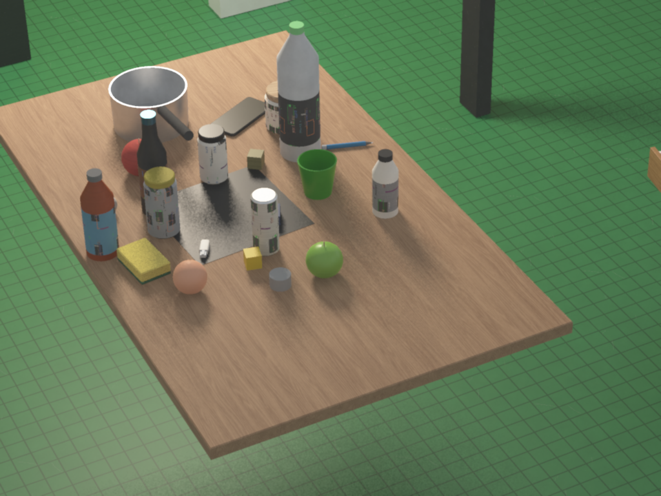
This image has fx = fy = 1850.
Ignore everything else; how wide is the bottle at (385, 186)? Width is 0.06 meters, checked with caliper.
0.06 meters
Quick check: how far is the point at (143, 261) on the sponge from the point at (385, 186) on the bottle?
0.6 meters
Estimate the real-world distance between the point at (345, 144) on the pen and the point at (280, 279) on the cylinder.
0.6 meters
